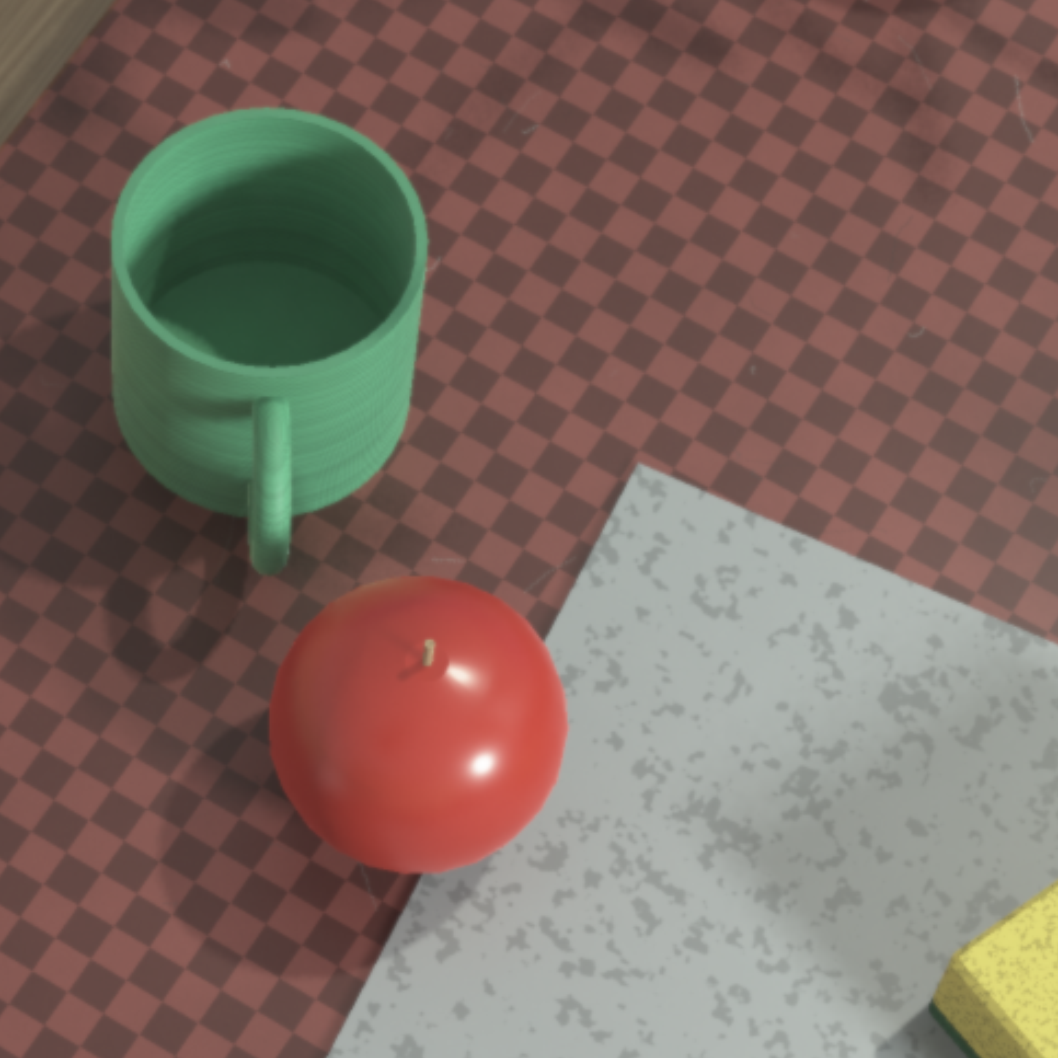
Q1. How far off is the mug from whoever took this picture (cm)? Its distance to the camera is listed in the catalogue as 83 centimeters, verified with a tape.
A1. 83 centimeters

